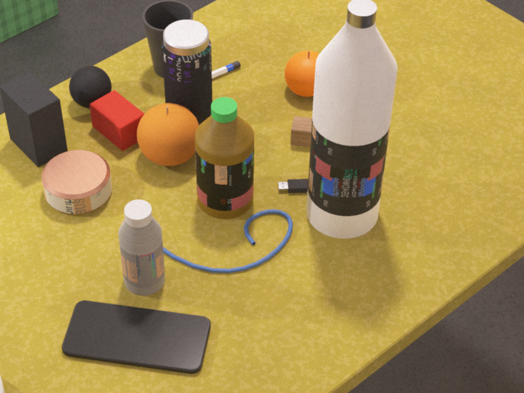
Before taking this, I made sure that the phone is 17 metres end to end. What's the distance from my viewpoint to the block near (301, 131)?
I'd estimate 1.46 metres.
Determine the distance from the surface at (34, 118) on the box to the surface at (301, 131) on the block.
It's about 0.34 metres.
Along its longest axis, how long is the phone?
It looks closer to 0.16 metres, so I'd double-check that 17 metres.
